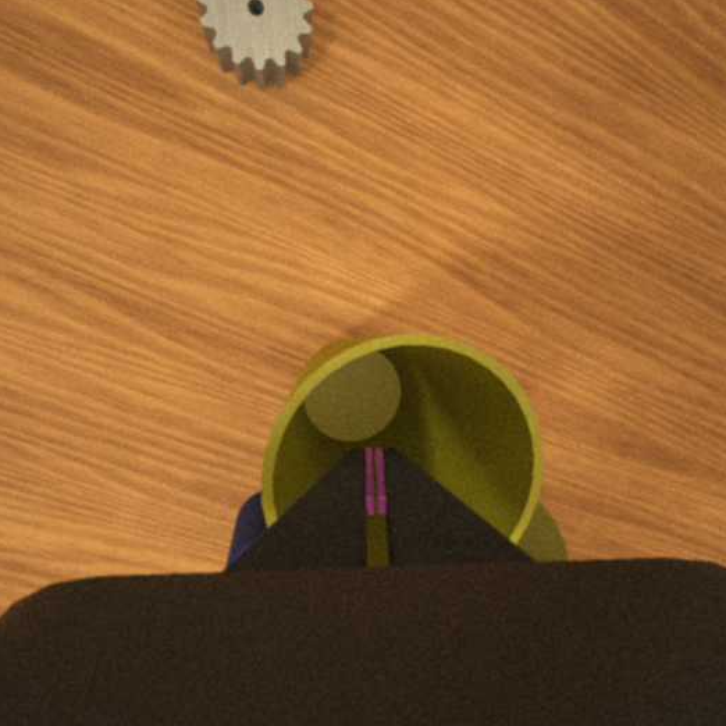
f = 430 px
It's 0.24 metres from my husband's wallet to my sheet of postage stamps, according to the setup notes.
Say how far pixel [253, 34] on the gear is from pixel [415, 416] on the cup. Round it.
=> 0.18 metres
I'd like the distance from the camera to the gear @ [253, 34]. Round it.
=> 0.18 metres
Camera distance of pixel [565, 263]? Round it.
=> 0.24 metres
